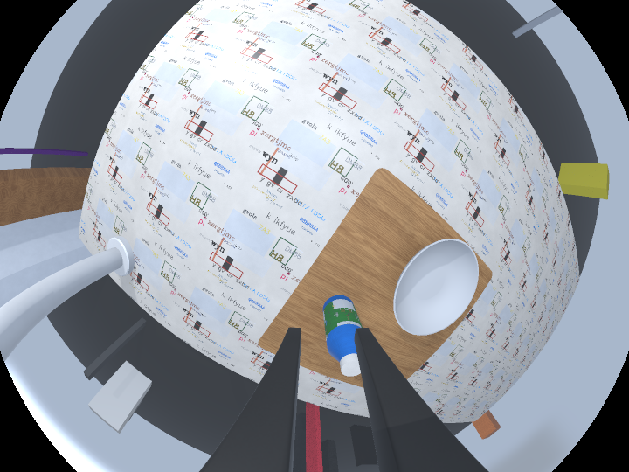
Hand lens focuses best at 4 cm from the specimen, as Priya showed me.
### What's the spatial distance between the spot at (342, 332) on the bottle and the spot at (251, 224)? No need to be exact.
approx. 21 cm

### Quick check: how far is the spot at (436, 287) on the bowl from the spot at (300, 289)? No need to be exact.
approx. 26 cm

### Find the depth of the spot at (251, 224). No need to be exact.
approx. 33 cm

